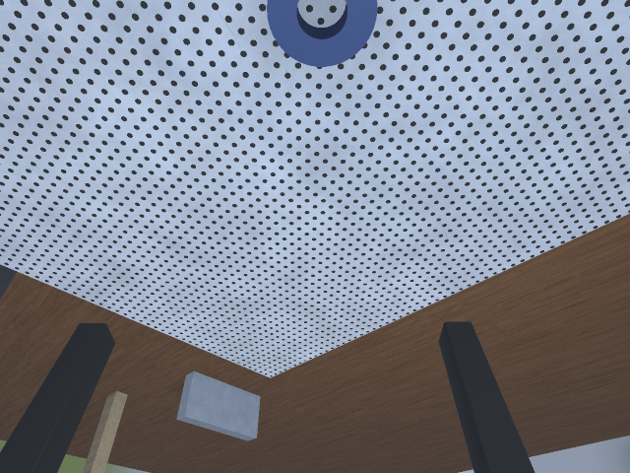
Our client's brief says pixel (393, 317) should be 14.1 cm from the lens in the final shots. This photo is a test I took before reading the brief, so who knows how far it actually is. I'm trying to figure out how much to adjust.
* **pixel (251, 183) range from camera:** 39.1 cm.
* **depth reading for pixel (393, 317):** 55.9 cm.
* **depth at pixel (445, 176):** 38.6 cm.
